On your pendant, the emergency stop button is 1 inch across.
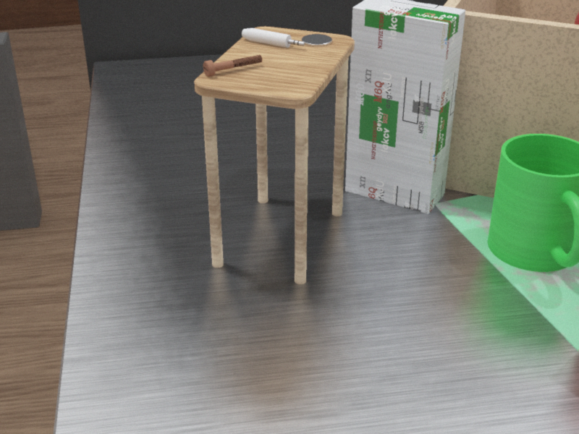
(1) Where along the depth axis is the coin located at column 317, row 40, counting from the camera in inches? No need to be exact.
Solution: around 26 inches
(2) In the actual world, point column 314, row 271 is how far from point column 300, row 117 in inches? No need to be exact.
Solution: around 6 inches
